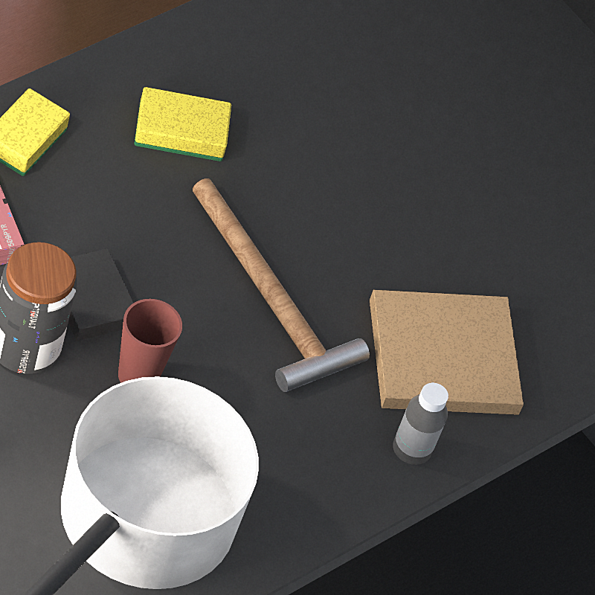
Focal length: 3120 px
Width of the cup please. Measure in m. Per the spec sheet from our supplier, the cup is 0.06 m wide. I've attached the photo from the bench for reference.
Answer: 0.06
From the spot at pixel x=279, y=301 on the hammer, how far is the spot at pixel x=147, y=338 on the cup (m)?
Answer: 0.18
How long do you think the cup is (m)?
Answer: 0.09
